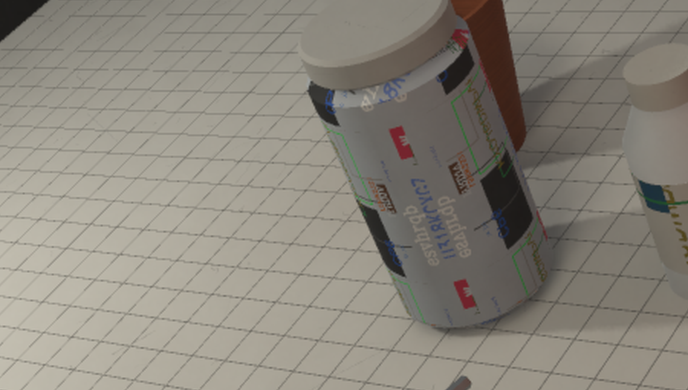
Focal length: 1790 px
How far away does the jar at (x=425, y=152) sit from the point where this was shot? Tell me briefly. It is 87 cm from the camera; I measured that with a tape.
The camera is 87 cm from the jar at (x=425, y=152).
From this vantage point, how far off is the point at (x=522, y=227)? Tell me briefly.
It's 91.4 cm away.
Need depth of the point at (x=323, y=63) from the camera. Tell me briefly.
The depth is 86 cm.
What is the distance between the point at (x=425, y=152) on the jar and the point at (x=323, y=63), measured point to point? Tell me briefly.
It comes to 6.6 cm.
